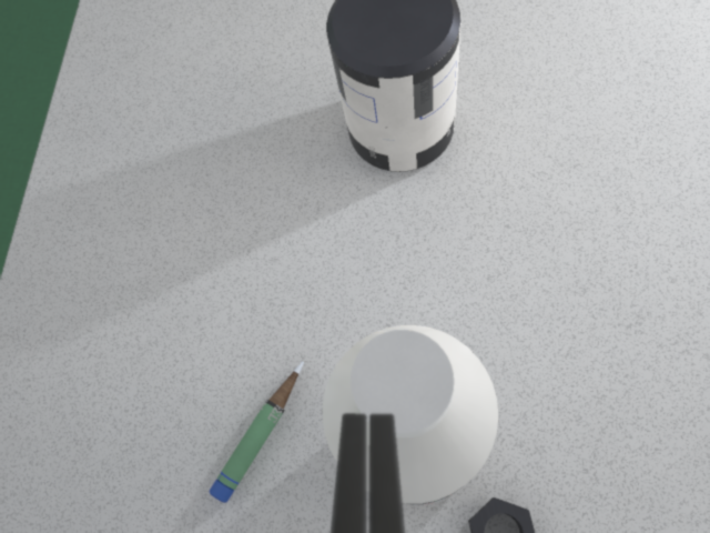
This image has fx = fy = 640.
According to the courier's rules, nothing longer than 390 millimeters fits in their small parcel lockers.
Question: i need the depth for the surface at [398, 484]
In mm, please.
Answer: The depth of the surface at [398, 484] is 108 millimeters.

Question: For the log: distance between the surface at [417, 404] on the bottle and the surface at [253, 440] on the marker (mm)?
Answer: The surface at [417, 404] on the bottle and the surface at [253, 440] on the marker are 214 millimeters apart.

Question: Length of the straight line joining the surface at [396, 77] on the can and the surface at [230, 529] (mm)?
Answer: The distance from the surface at [396, 77] on the can to the surface at [230, 529] is 270 millimeters.

